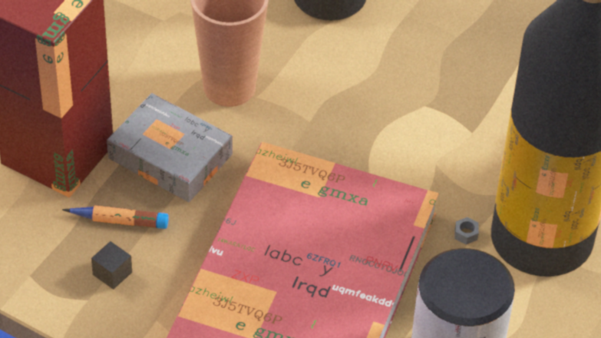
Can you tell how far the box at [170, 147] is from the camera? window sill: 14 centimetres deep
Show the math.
Physical size ≈ 9.1 cm
Edges: (124, 122), (216, 172)
Size in pixels = √((216 − 124)² + (172 − 122)²) = 105 px
Focal length ≈ 2040 px
Distance from the camera = focal length × physical size ÷ size in pixels = 2040 × 9.1 ÷ 105 = 176.8 cm
